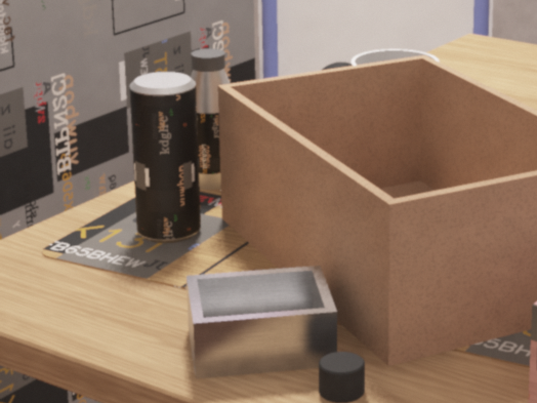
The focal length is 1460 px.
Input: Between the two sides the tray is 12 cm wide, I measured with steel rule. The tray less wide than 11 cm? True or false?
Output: false
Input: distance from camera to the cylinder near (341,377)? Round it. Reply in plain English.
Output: That's 114 cm.
